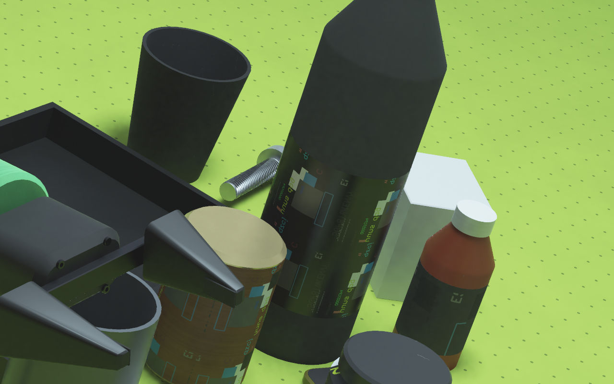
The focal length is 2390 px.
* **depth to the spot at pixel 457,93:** 7.2 feet
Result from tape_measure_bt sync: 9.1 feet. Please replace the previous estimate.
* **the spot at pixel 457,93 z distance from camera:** 9.1 feet
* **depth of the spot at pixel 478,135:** 8.8 feet
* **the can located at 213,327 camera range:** 6.6 feet
